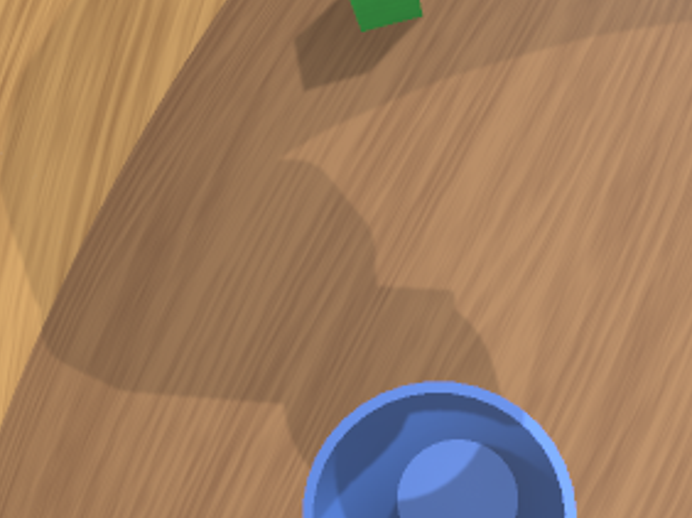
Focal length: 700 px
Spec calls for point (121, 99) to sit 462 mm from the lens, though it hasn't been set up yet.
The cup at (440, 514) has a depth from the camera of 244 mm.
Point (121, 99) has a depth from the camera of 336 mm.
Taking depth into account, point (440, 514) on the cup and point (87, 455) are 159 mm apart.
